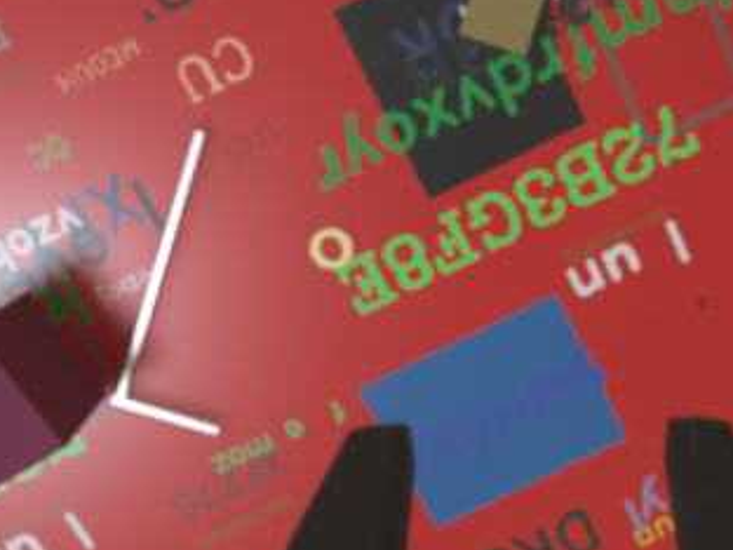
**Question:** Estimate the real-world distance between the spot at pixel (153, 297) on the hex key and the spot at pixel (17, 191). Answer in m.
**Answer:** 0.047 metres

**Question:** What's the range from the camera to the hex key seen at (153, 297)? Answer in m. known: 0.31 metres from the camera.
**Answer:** 0.31 metres

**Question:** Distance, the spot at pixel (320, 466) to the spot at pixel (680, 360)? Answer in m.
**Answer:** 0.117 metres

